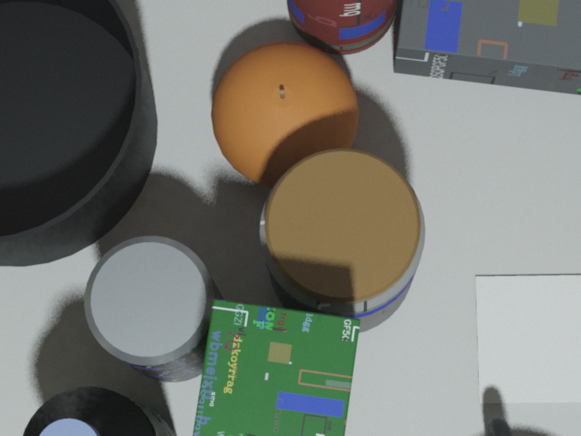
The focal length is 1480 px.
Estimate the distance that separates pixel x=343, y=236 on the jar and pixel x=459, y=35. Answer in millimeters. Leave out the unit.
167
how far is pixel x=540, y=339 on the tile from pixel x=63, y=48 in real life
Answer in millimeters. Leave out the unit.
332
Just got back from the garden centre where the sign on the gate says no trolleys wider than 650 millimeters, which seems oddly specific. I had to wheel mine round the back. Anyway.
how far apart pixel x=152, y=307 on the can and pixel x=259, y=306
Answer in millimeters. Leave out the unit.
99
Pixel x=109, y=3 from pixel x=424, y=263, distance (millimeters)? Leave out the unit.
235
